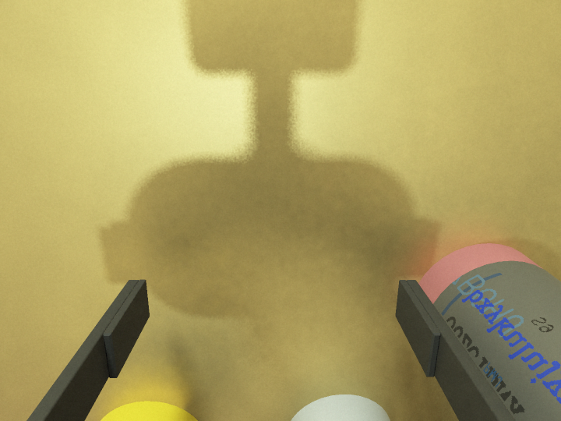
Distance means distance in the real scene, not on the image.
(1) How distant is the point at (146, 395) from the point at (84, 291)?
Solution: around 5.7 cm
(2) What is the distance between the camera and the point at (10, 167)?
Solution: around 14.1 cm
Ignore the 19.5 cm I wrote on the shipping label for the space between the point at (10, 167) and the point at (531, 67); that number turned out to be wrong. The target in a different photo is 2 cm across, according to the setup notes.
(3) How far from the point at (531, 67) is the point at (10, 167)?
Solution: around 18.3 cm
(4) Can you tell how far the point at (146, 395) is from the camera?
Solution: around 18 cm
